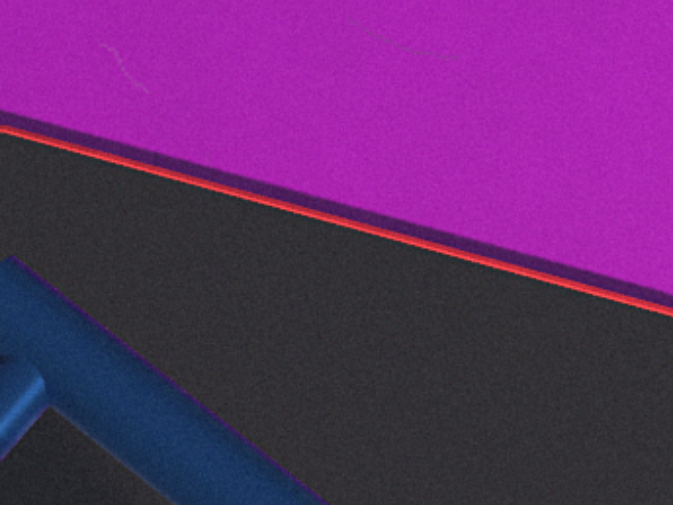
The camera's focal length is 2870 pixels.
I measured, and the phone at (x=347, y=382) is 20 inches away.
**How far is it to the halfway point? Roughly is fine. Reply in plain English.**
That comes to 10 inches.

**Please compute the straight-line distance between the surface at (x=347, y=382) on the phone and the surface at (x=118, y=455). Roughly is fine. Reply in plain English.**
It comes to 8 inches.

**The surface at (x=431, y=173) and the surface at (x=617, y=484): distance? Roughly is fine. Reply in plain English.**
Straight line: 3 inches.

